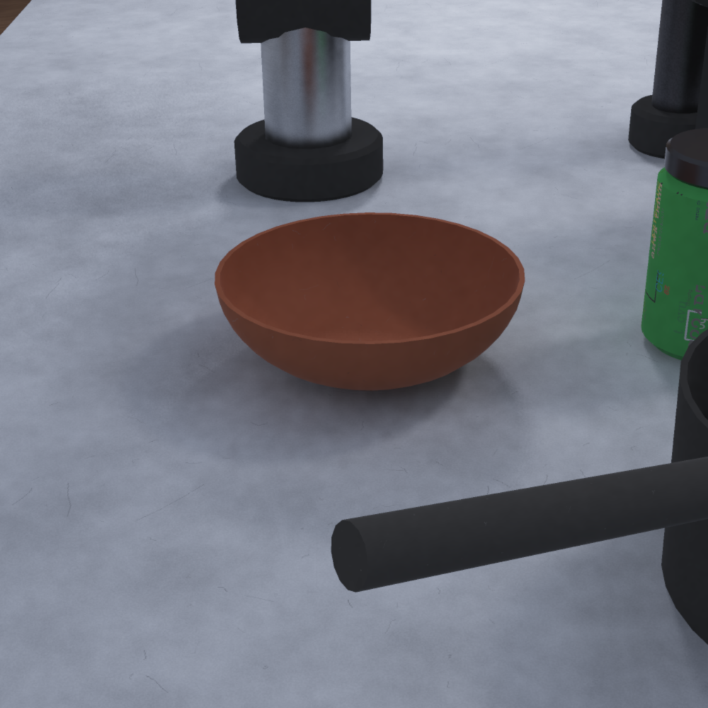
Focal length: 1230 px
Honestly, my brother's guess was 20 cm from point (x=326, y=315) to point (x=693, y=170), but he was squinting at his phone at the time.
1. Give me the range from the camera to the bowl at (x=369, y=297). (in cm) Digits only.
77
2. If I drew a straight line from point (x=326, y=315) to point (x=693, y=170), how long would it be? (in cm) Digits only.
23
